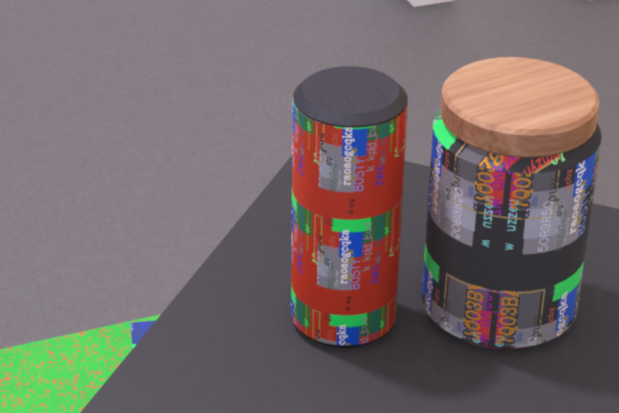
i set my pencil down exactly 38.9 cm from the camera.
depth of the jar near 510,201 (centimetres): 69.4
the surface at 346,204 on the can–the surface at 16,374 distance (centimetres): 60.8
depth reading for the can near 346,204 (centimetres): 69.6
